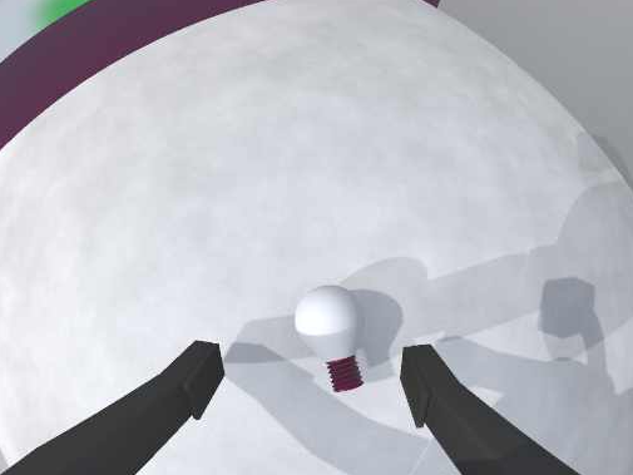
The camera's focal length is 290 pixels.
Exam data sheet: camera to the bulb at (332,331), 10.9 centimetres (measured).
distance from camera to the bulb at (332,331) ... 10.9 centimetres
